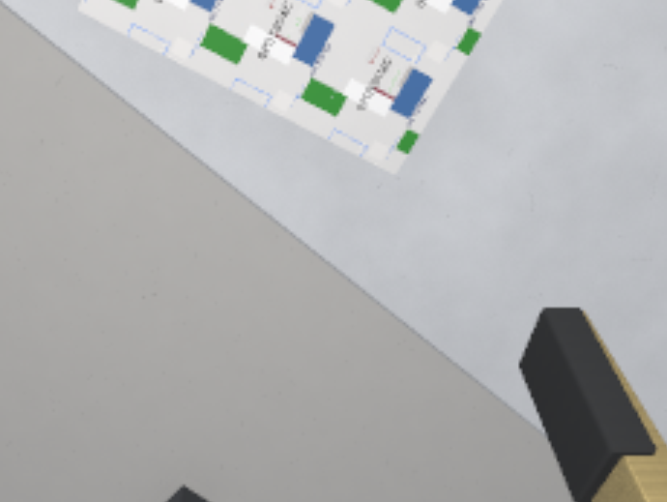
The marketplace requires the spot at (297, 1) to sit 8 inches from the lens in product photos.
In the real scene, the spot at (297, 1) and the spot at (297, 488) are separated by 57 inches, point to point.
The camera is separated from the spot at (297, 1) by 11 inches.
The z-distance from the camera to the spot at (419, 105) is 12 inches.
